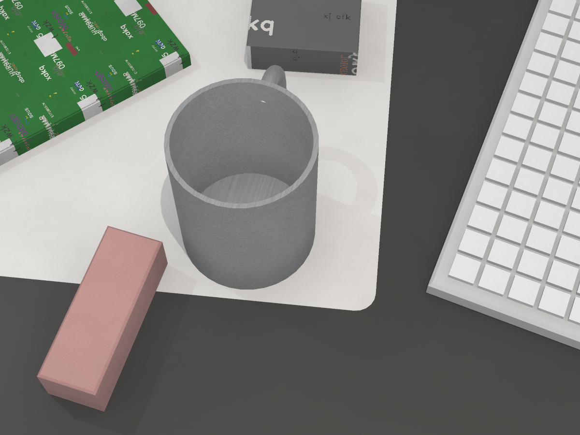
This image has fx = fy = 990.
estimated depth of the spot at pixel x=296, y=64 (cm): 69
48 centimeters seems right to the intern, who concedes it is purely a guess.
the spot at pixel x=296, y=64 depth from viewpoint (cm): 69
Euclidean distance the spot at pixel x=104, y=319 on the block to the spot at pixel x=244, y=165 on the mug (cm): 14
